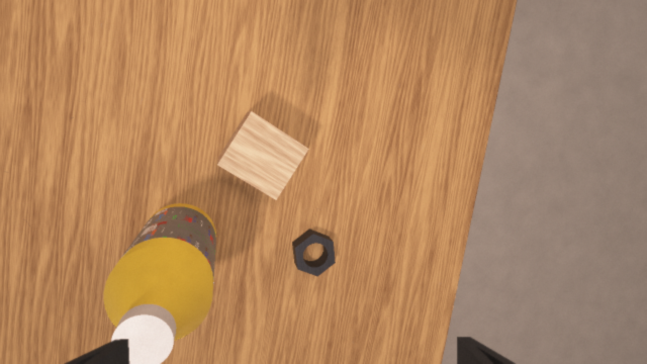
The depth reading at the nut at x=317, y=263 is 43.1 centimeters.
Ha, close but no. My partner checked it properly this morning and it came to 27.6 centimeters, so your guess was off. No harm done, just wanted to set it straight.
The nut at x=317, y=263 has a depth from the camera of 27.6 centimeters.
